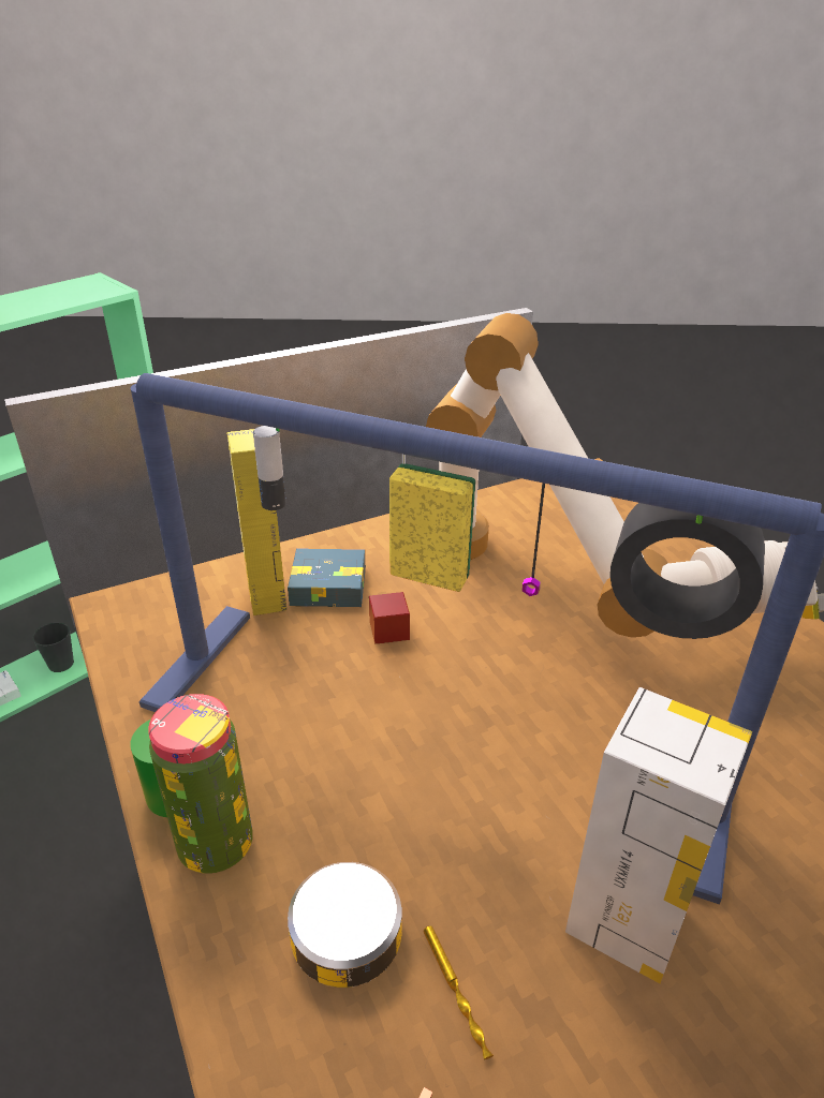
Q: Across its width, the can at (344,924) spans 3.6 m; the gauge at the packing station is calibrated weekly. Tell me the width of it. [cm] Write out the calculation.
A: 3.6 m can't be right, so I'll go by the picture.
Depth ~ 60.4 cm
Edges: (289, 924), (400, 924)
Span in pixels = 400 - 289 = 111 px
Focal length ~ 820 px
True span = depth * span in pixels / focal length = 60.4 * 111 / 820 = 8.2 cm
